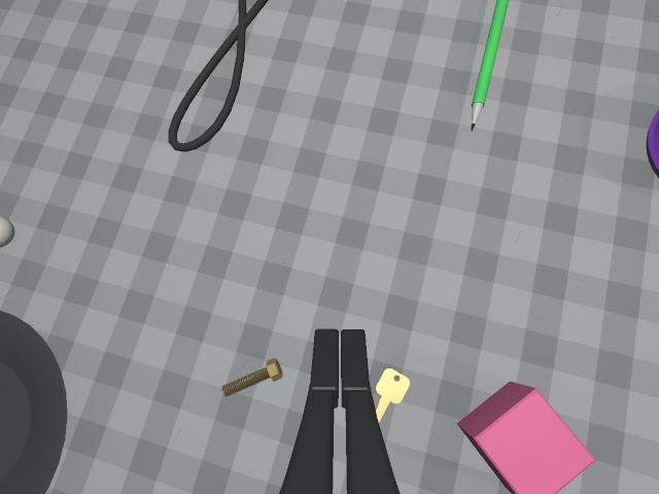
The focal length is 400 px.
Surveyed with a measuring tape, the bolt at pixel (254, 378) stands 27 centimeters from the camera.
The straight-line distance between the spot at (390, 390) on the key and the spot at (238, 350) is 10.8 centimeters.
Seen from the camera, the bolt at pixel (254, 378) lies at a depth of 27 centimeters.
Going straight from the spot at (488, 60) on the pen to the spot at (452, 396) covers 24.9 centimeters.
